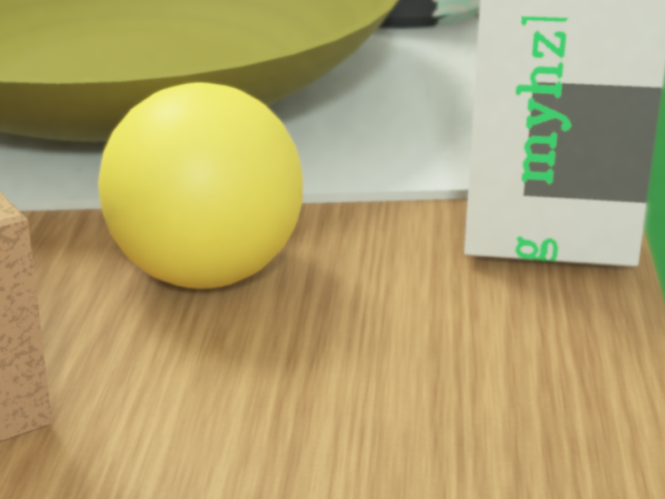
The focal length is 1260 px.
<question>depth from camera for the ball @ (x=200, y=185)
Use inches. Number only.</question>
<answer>9.9</answer>
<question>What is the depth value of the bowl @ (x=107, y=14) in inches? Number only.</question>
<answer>16.5</answer>
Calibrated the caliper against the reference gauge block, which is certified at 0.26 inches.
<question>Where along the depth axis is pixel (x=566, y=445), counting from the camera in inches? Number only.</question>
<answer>9</answer>
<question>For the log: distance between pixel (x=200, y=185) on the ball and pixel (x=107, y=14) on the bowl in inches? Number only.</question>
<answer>7.4</answer>
